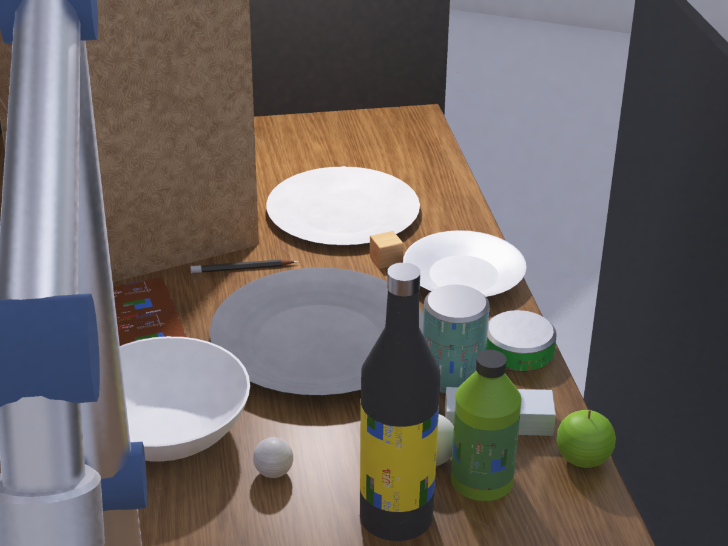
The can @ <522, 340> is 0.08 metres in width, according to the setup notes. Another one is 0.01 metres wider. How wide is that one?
0.09 metres

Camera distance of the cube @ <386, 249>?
roughly 1.72 metres

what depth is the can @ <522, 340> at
roughly 1.55 metres

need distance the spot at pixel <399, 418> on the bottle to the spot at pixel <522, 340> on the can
roughly 0.35 metres

